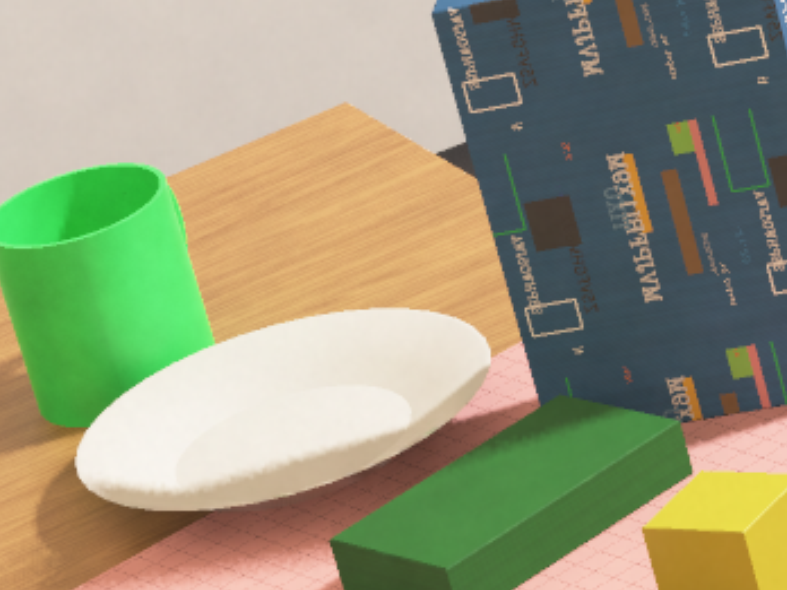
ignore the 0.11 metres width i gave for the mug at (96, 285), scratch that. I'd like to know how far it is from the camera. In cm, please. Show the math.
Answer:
Real size ≈ 8.9 cm
Endpoints: (13, 320), (190, 264)
Size in the image = √((190 - 13)² + (320 - 264)²) = 186 px
Focal length ≈ 6260 px
Depth = focal length × real size / size in the image = 6260 × 8.9 / 186 = 299.5 cm
